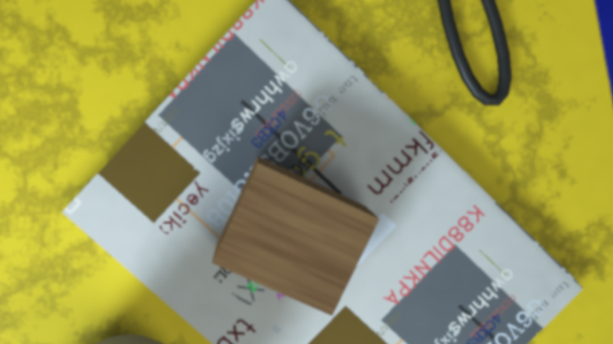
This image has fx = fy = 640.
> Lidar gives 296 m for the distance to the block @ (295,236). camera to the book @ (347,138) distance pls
Roughly 330 millimetres.
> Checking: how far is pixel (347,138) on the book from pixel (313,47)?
Estimated: 49 millimetres.
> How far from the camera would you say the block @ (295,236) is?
I think there's been a mix-up: it looks like 296 millimetres, not 296 m.
